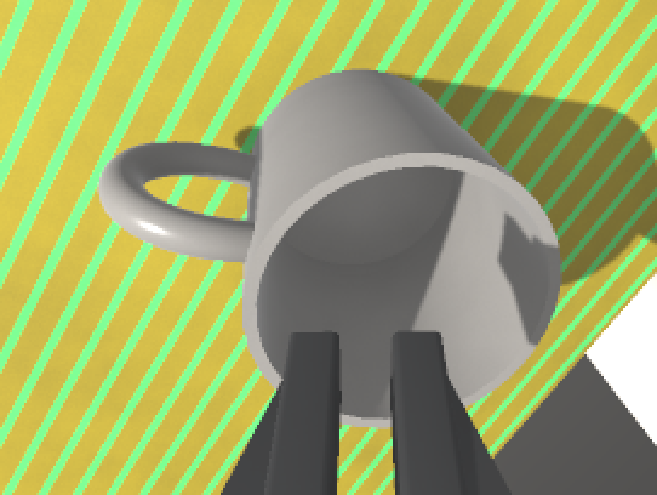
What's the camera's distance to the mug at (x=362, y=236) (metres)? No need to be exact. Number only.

0.21

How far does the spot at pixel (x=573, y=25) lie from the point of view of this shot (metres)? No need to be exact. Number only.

0.18

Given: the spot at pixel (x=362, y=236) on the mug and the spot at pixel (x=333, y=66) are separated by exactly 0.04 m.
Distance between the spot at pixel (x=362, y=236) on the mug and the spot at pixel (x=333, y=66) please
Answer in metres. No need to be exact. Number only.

0.04

